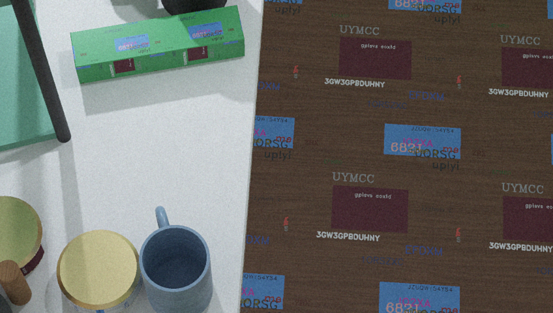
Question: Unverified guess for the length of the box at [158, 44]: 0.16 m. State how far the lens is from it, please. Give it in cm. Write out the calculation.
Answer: Actual span ≈ 18.4 cm
Opposite edges: (73, 58), (242, 30)
Span in the image = √((242 - 73)² + (58 - 30)²) = 171 px
Focal length ≈ 1280 px
Depth = focal length · actual span / span in the image = 1280 · 18.4 / 171 = 137.7 cm
